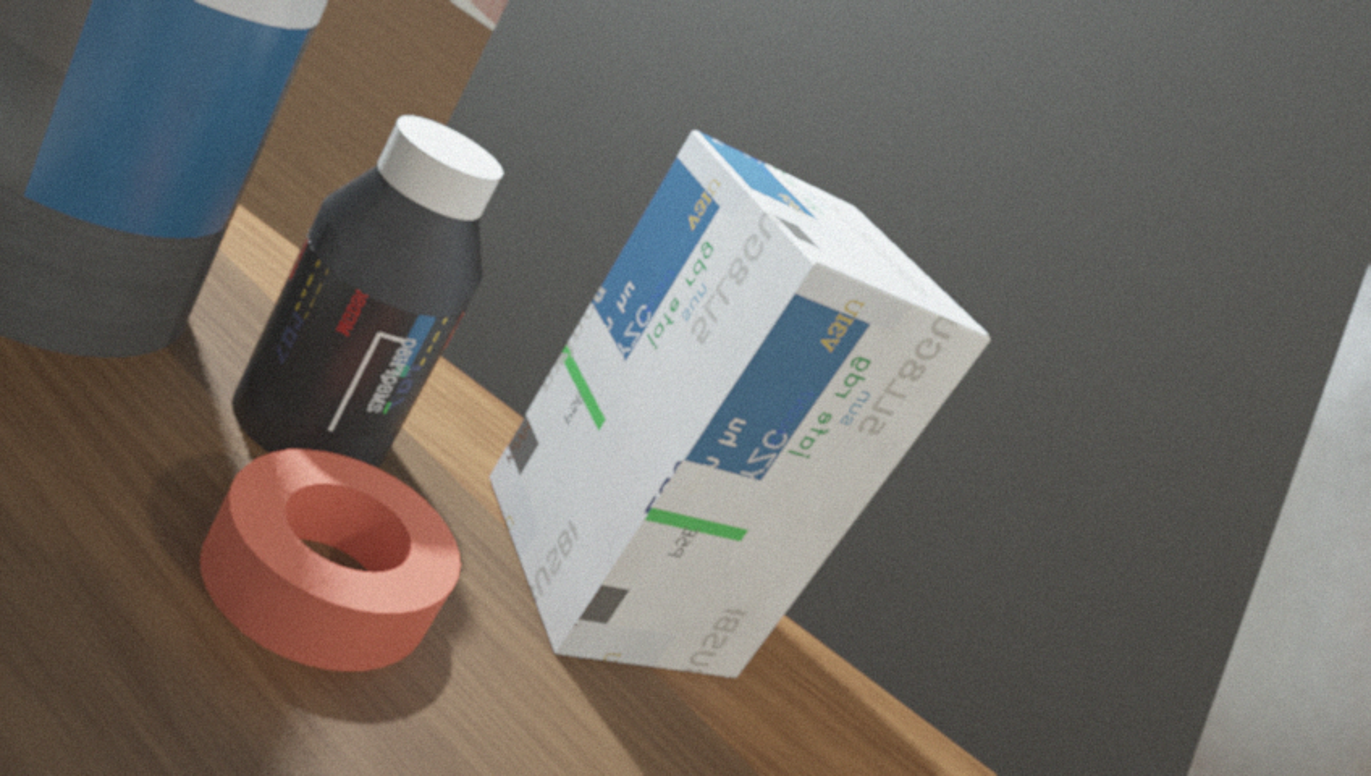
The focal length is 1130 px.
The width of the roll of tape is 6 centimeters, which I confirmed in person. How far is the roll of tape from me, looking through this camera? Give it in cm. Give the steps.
Actual size ≈ 6.0 cm (given)
Edges: (221, 507), (436, 615)
Apparent size = √((436 − 221)² + (615 − 507)²) = 241 px
Depth = focal length × actual size ÷ apparent size = 1130 × 6.0 ÷ 241 = 28.1 cm
